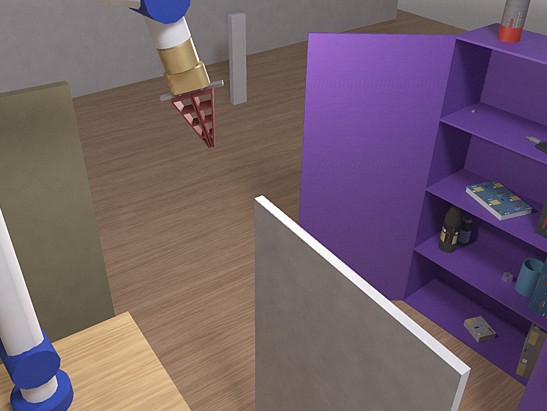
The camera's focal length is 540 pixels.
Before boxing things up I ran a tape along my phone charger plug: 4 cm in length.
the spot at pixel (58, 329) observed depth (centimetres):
119
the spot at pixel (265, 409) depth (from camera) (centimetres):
147
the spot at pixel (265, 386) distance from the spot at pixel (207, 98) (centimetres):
262
